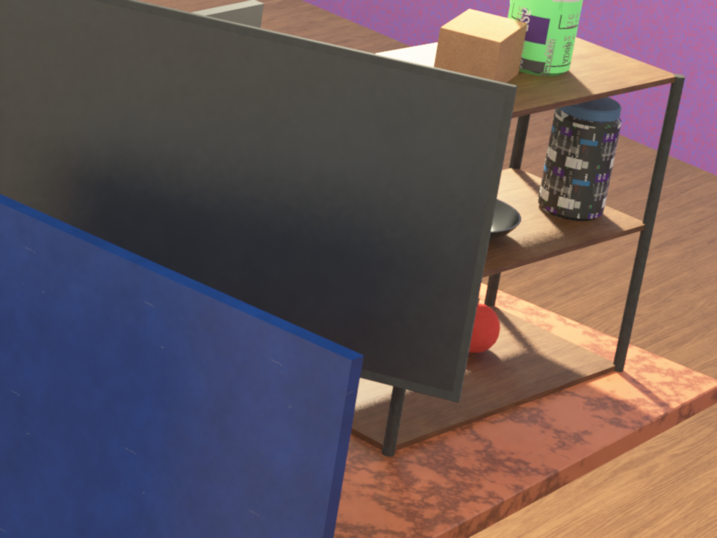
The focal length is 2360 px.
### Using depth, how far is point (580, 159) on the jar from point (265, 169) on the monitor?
1.7 ft

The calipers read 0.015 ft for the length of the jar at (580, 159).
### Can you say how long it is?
0.015 ft can't be right. It looks like about 0.5 ft.

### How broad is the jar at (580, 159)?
0.3 ft

